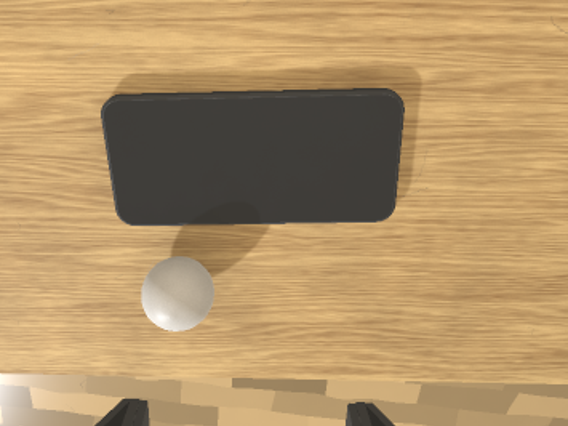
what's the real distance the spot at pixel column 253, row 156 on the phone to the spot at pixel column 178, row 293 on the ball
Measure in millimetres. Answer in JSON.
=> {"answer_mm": 80}
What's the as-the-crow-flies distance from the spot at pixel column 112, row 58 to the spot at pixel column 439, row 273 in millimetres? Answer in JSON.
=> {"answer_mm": 216}
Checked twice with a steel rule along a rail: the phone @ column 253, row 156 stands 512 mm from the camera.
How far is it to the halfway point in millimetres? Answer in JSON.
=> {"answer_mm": 256}
